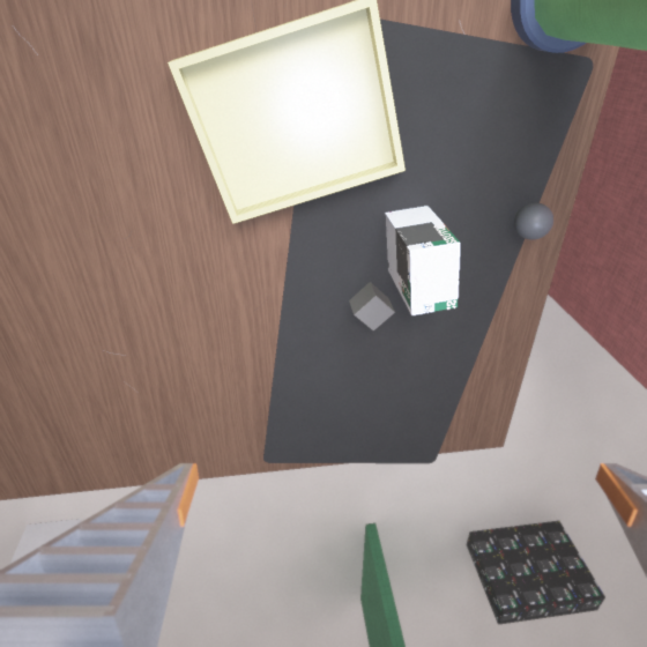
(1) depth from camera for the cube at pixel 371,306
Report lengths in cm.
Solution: 52.7 centimeters
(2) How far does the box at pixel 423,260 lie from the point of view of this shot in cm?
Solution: 43.1 centimeters
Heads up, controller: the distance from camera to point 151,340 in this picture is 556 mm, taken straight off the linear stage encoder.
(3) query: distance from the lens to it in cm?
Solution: 55.6 centimeters
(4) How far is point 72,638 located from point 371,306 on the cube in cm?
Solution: 46.1 centimeters
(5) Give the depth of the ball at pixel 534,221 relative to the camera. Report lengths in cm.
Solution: 49.3 centimeters
